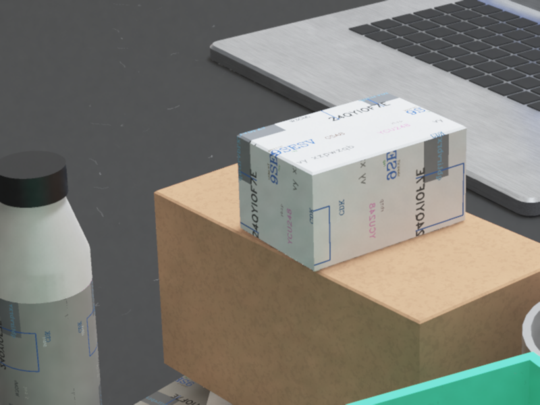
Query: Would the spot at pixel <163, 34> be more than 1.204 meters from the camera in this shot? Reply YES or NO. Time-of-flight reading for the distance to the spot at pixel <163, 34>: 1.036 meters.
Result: NO
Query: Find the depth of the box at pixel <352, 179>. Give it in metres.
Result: Roughly 0.545 meters
